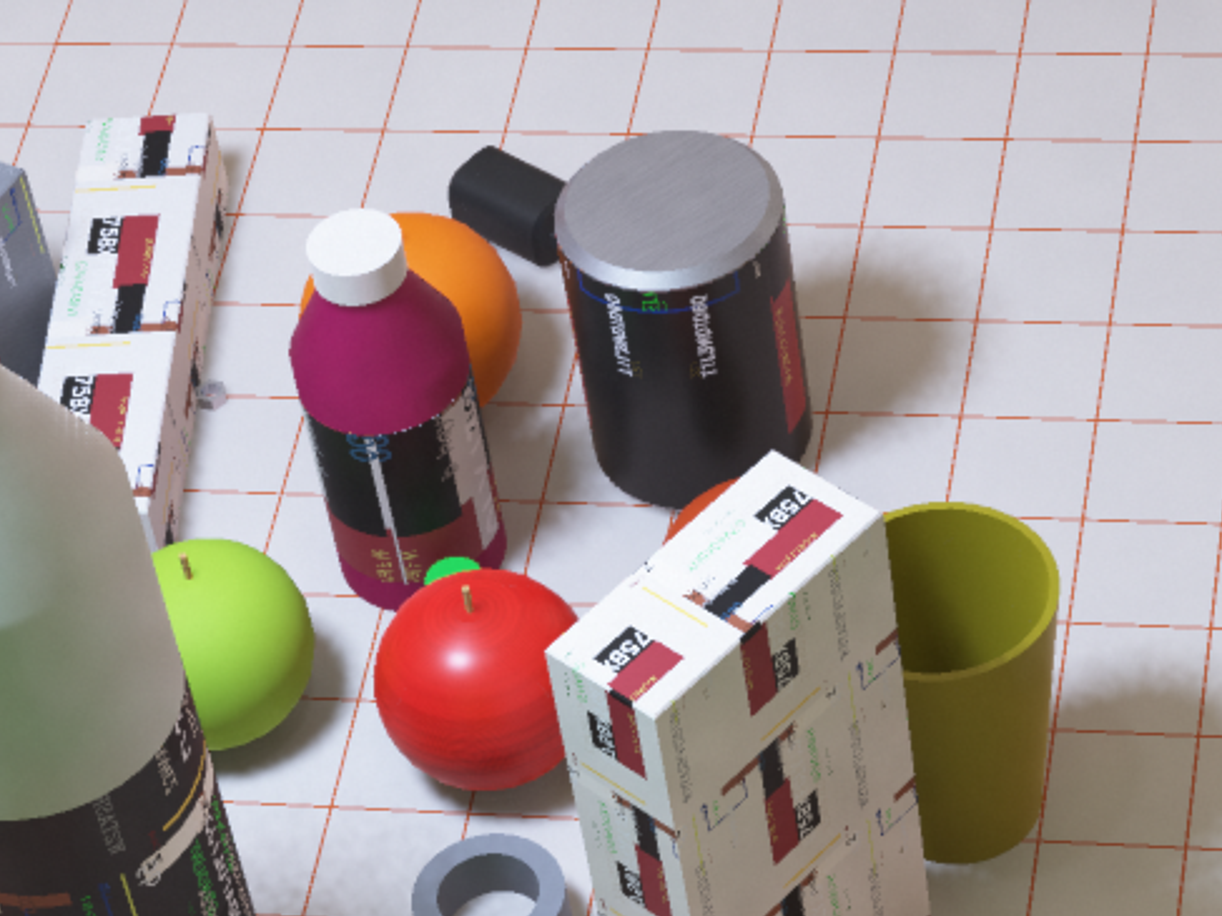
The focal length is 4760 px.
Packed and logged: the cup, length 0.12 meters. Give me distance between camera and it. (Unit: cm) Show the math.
Physical size = 12.0 cm (your figure)
Endpoints: (966, 503), (1006, 849)
Size in pixels = √((1006 − 966)² + (849 − 503)²) = 348 px
Distance = focal length × physical size / size in pixels = 4760 × 12.0 / 348 = 164.1 cm
